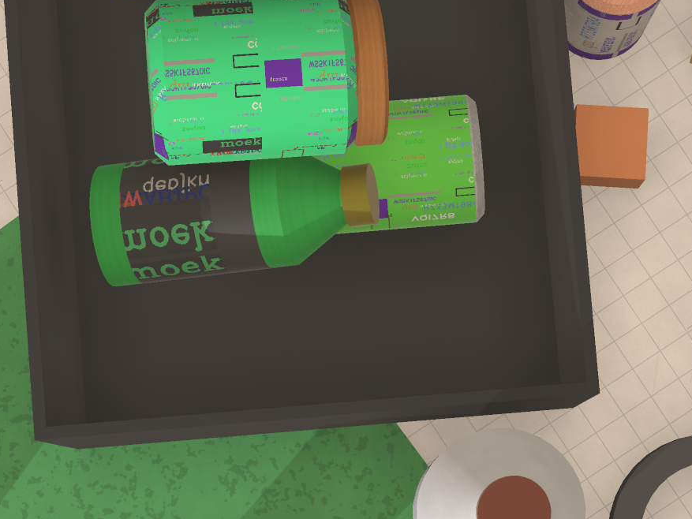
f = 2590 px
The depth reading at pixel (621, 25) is 1.273 metres.
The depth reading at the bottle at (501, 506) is 1.051 metres.
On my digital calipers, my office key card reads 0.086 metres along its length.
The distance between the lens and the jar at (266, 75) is 1.195 metres.
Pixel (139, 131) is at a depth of 1.369 metres.
